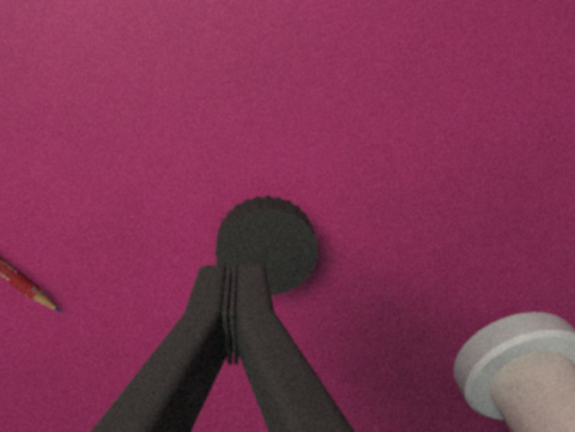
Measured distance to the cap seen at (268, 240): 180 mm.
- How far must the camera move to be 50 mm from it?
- 130 mm.
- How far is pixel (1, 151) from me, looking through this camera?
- 162 mm.
